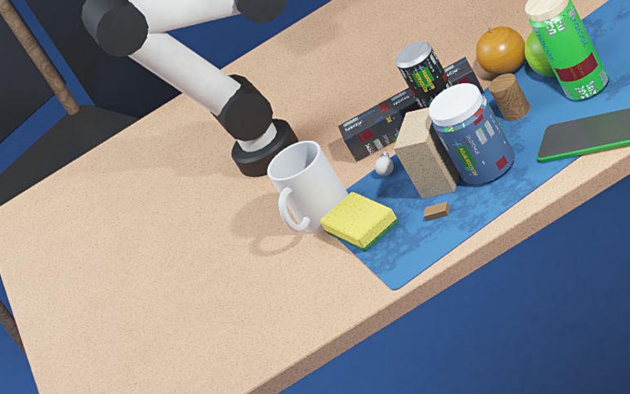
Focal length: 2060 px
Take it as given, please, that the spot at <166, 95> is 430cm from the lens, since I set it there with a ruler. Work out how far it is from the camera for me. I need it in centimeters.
430

